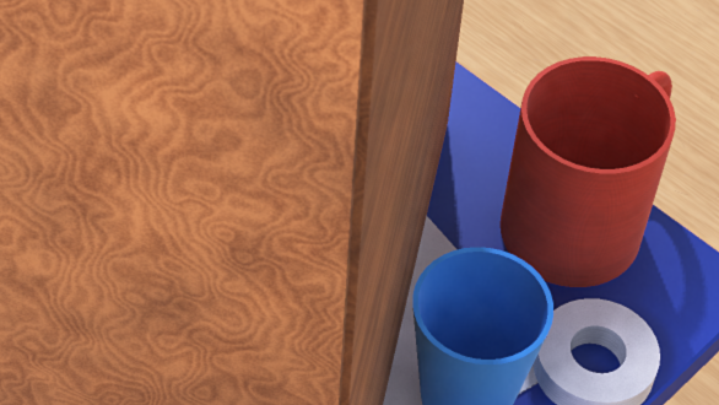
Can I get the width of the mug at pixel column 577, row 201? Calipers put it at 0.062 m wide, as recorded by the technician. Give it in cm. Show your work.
Physical size = 6.2 cm (given)
Answer: 6.2 cm
